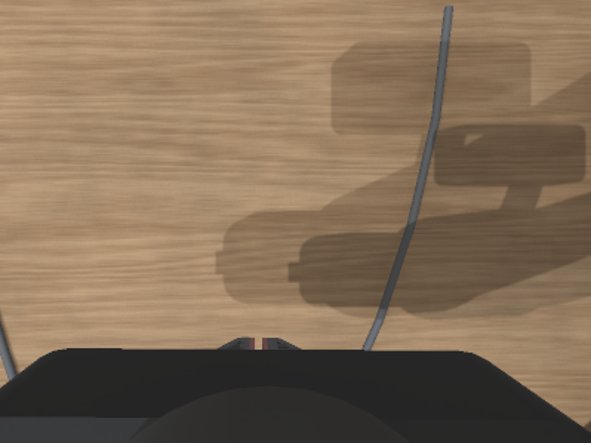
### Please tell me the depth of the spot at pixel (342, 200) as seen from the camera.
Roughly 25.2 centimetres.

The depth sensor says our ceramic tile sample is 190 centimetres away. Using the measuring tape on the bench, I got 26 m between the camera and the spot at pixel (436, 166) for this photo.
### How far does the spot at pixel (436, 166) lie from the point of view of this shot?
That 26 m doesn't fit this picture. I'd estimate 25.8 centimetres.

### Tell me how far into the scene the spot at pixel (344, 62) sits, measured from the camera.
Roughly 24.6 centimetres.

